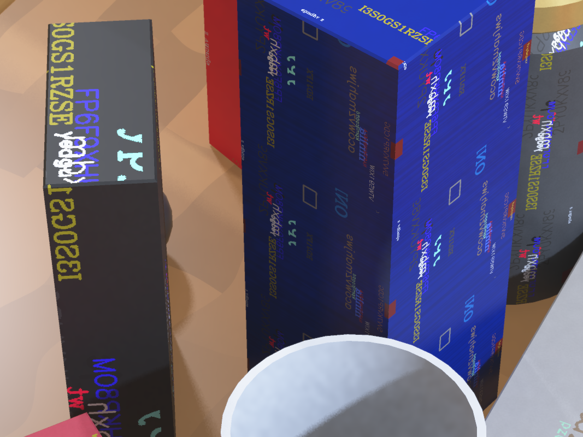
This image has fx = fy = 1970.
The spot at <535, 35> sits 70.4 cm from the camera.
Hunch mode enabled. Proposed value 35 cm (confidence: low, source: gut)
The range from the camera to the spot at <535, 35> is 70.4 cm.
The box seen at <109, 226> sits 63.2 cm from the camera.
